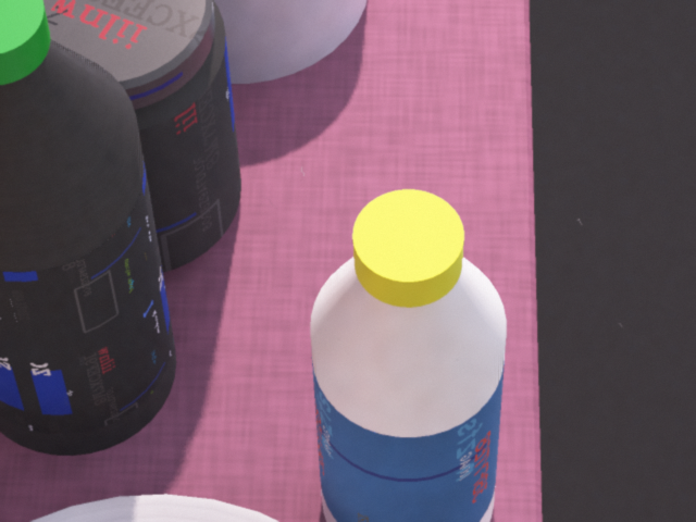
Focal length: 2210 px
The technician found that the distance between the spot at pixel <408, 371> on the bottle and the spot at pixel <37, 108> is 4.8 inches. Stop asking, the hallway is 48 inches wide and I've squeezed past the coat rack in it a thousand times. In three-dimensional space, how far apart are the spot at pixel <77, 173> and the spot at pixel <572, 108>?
Straight line: 49.5 inches.
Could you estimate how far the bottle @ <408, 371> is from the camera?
23.3 inches from the camera.
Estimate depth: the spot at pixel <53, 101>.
The depth is 23.4 inches.
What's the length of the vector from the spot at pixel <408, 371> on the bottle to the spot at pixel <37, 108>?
Straight line: 4.8 inches.
